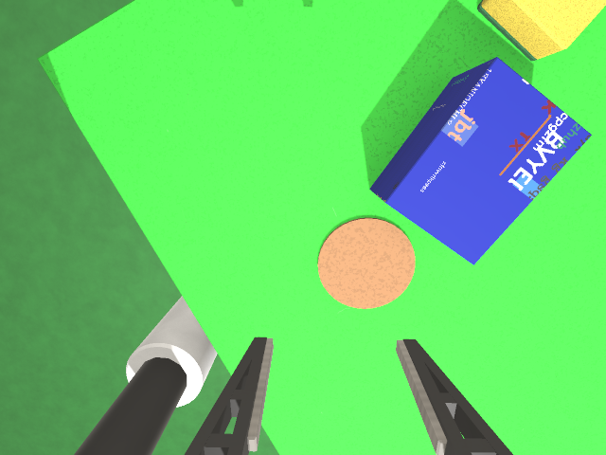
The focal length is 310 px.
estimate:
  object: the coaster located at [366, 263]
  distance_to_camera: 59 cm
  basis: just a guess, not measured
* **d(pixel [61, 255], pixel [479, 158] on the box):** 136 cm
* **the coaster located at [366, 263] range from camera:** 33 cm
